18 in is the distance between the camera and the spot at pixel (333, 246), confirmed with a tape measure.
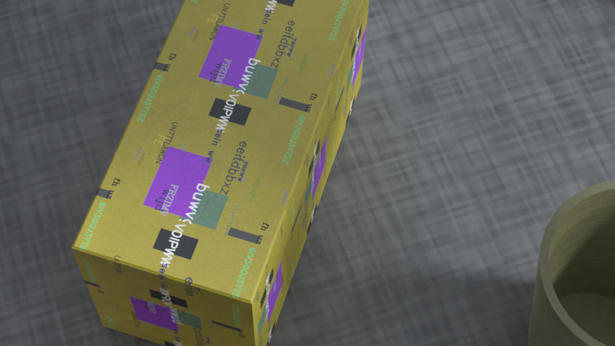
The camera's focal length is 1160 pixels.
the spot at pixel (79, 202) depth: 18 in
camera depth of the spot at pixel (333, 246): 18 in
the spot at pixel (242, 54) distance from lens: 16 in
